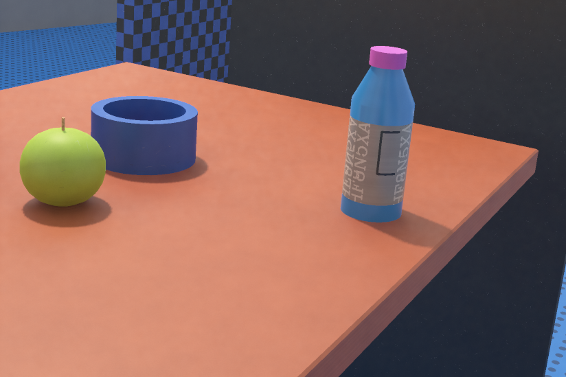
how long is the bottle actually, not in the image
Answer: Along its longest axis, the bottle measures 0.145 meters.
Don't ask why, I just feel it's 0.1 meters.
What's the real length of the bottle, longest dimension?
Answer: The true length of the bottle, not its pixel size, is 0.145 meters.
